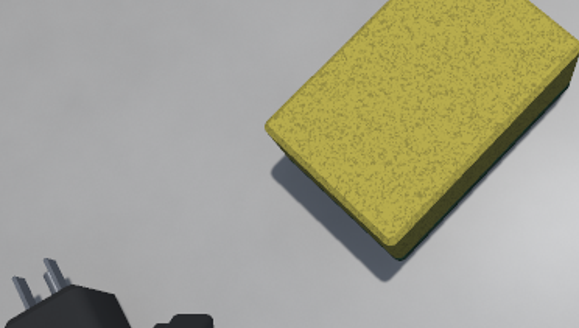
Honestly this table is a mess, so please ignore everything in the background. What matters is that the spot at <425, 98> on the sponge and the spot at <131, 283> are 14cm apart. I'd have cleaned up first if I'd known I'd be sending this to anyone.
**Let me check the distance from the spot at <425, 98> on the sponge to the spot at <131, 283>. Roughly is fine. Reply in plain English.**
It comes to 14cm.

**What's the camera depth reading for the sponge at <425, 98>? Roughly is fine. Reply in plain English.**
Depth: 28cm.

